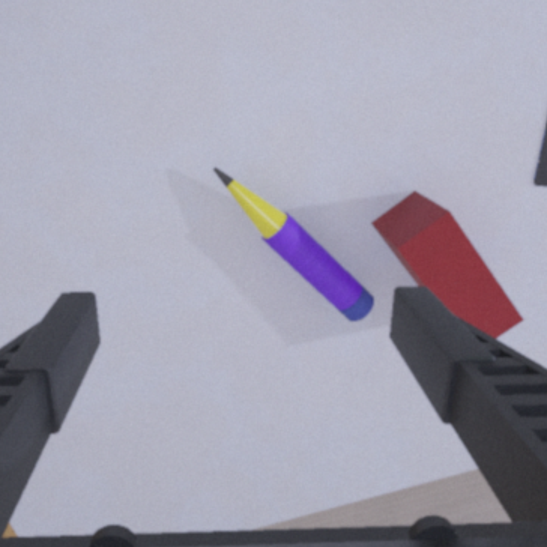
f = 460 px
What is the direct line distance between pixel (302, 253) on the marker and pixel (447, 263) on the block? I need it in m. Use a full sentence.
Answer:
The 3D distance between pixel (302, 253) on the marker and pixel (447, 263) on the block comes to 0.065 m.
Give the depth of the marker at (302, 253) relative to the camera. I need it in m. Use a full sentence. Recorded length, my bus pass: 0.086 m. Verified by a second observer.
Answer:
Seen from the camera, the marker at (302, 253) lies at a depth of 0.225 m.
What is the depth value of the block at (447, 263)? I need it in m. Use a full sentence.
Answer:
The camera sees the block at (447, 263) at a depth of 0.215 m.
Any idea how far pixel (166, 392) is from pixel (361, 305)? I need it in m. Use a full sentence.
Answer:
As the crow flies, pixel (166, 392) to pixel (361, 305) is 0.122 m.
